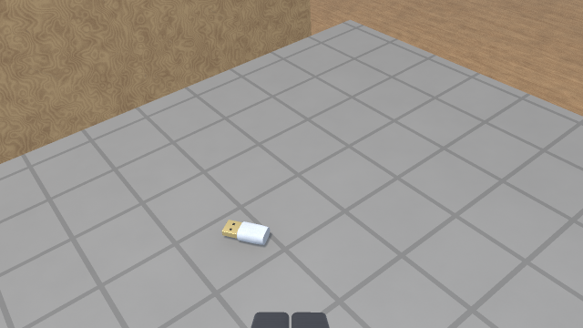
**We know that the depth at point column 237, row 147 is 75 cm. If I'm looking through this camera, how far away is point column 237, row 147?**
75 cm.

